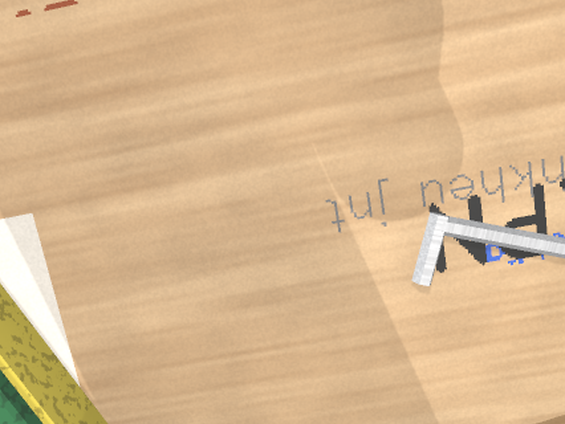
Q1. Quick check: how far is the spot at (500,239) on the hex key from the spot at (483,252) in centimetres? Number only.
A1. 0.6

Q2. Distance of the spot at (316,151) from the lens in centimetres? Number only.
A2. 12.2

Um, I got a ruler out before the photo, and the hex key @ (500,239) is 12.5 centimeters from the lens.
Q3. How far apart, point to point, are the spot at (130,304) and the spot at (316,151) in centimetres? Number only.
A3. 6.2

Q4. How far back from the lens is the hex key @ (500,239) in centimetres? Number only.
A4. 12.5

